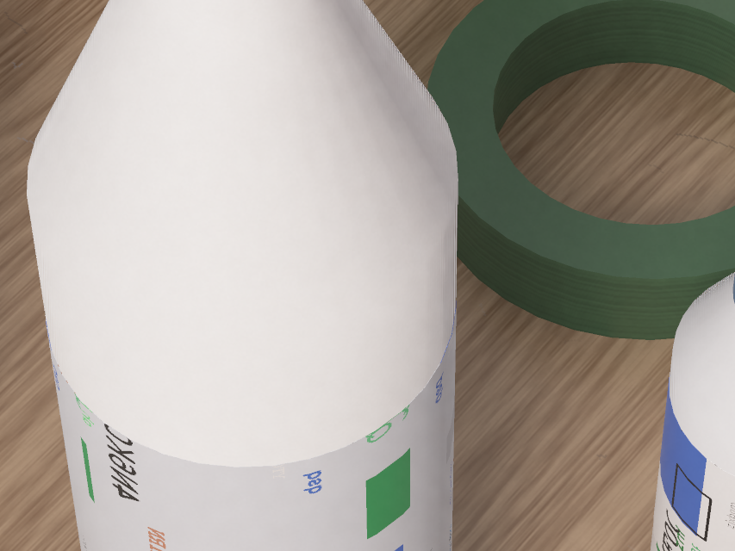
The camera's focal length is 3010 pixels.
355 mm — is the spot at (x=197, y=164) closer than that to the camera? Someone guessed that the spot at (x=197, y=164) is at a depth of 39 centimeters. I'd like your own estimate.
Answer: No
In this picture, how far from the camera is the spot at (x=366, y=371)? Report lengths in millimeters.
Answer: About 524 mm from the camera.
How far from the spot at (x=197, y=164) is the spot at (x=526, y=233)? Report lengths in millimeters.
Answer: Approximately 248 mm.
